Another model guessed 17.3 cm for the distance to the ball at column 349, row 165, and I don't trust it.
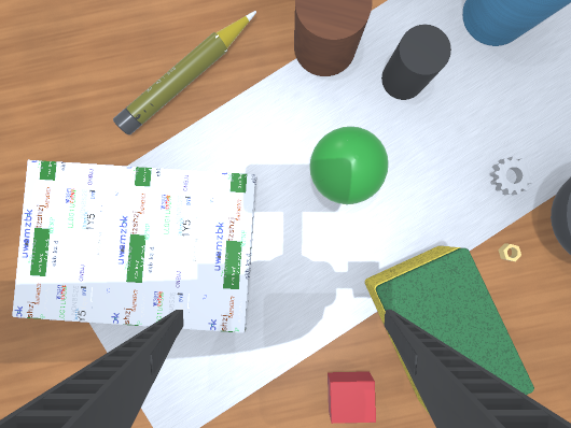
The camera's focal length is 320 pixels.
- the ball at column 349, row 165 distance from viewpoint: 20.9 cm
